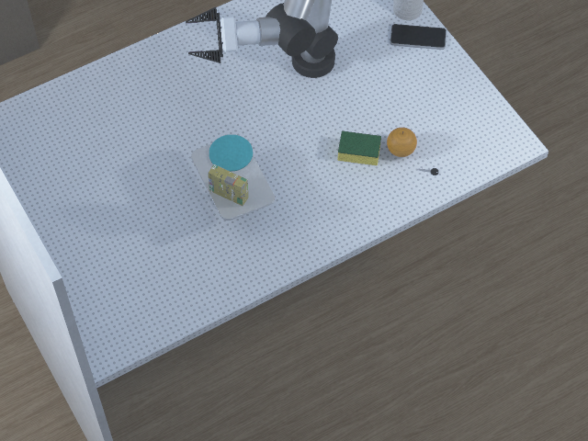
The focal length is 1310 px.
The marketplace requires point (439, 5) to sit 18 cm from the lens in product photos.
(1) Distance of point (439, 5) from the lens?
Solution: 455 cm
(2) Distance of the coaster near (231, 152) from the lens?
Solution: 308 cm
